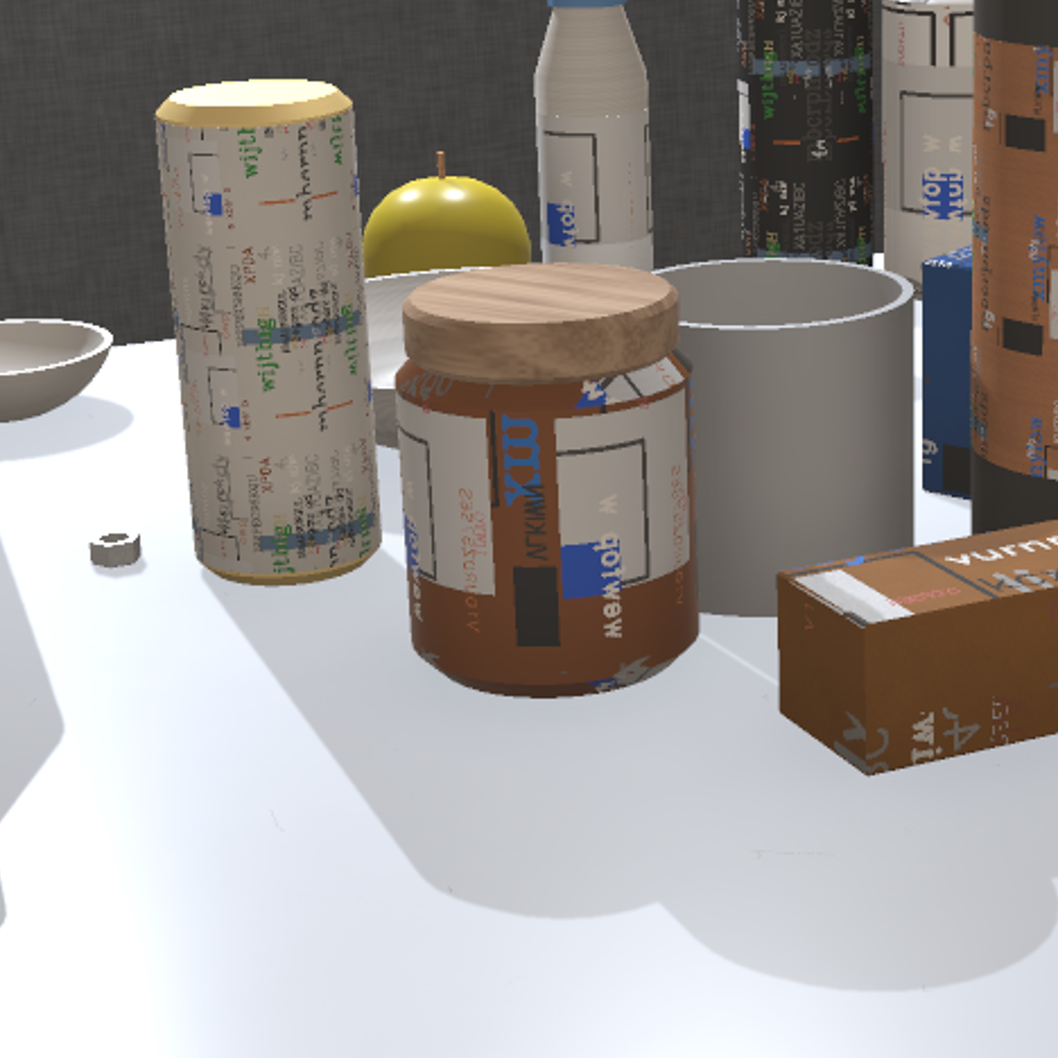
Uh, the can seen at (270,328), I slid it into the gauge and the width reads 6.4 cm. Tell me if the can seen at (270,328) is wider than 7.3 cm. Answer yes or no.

no

